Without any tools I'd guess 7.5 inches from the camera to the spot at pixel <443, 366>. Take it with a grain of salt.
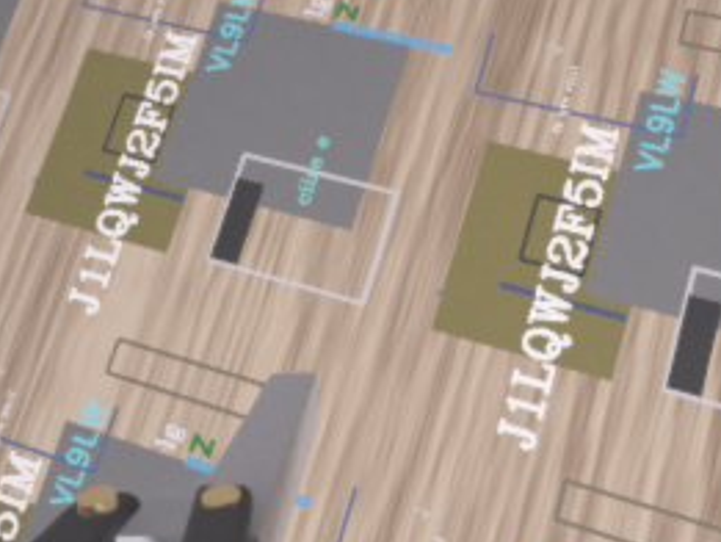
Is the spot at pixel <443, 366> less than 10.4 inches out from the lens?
no
